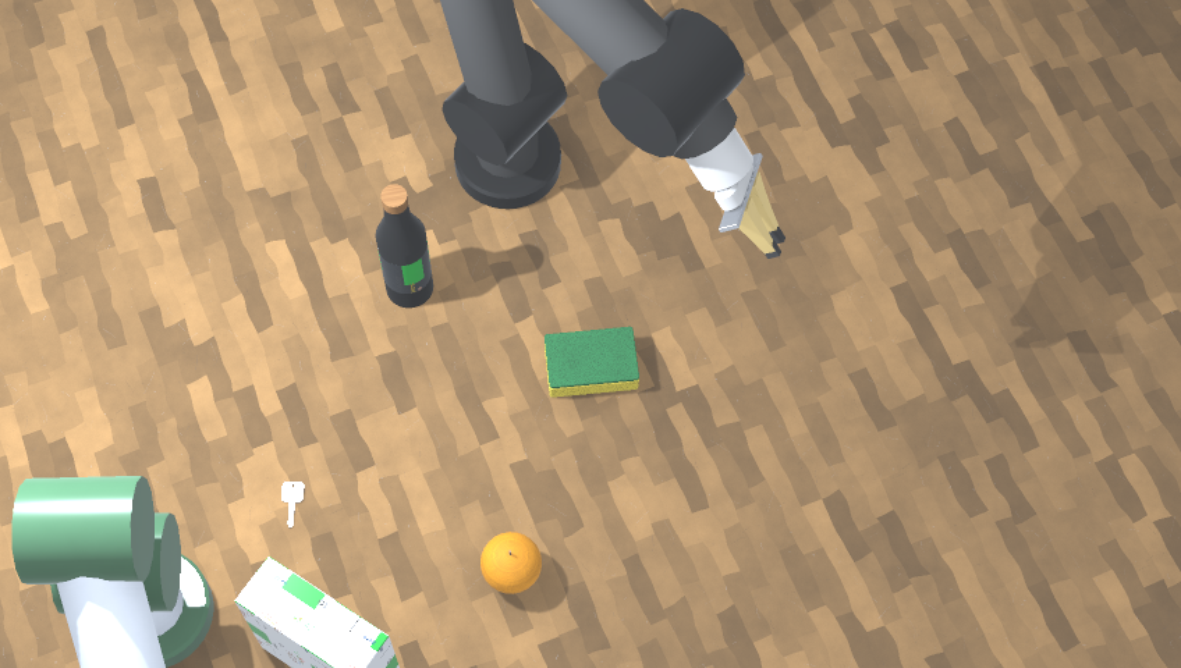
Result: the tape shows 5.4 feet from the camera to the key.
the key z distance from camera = 5.4 feet
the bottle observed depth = 5.4 feet
